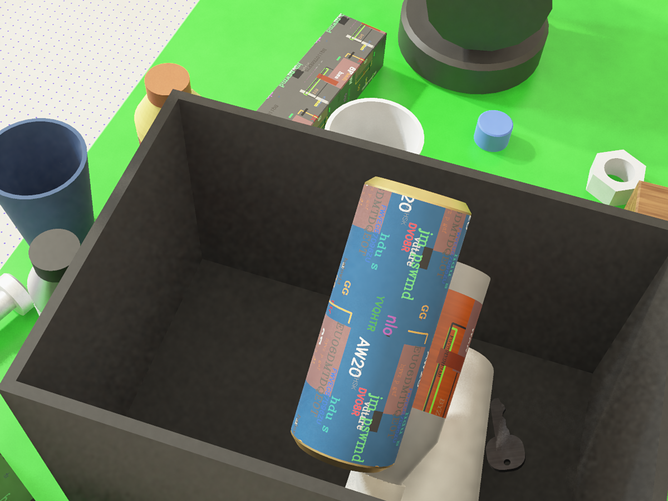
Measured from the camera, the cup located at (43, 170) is 63 cm away.
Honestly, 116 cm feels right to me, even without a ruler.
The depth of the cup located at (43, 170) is 63 cm.
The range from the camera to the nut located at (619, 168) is 70 cm.
